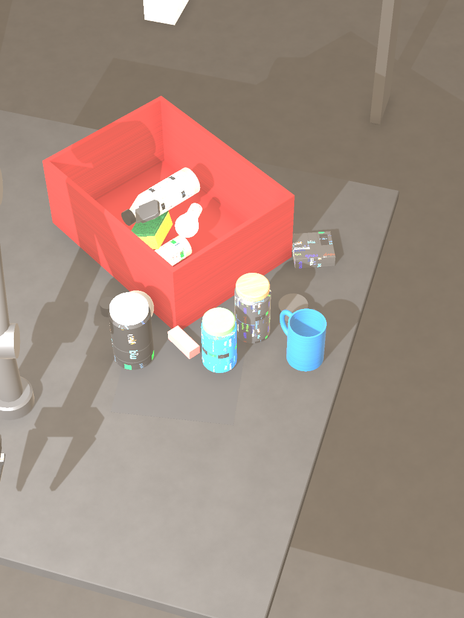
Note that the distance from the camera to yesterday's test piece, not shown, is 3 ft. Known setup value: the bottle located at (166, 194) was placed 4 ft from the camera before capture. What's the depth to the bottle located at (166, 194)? 4 ft
